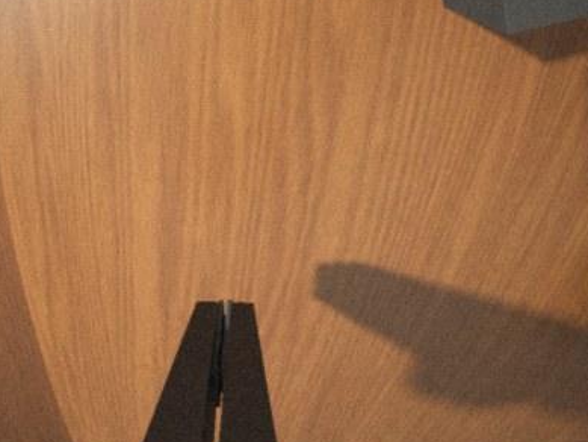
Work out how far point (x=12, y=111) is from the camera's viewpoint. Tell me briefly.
Roughly 13 centimetres.
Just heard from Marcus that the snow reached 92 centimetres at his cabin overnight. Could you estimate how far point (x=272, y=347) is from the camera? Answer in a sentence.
It's 20.2 centimetres away.
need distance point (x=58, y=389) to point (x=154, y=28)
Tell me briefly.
About 20.6 centimetres, straight-line.
